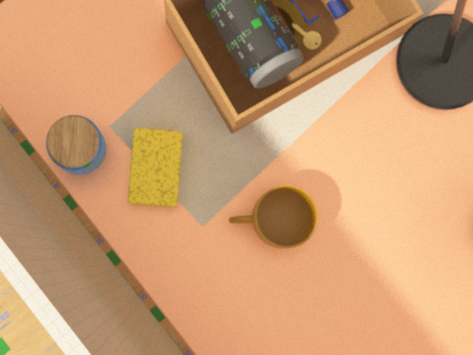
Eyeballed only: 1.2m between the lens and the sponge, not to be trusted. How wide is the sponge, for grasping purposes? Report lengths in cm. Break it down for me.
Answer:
Distance from the camera ≈ 166.8 cm
Edges: (131, 165), (179, 169)
Apparent size = √((179 − 131)² + (169 − 165)²) = 48 px
Focal length ≈ 1130 px
True size = distance from the camera × apparent size ÷ focal length = 166.8 × 48 ÷ 1130 = 7.1 cm
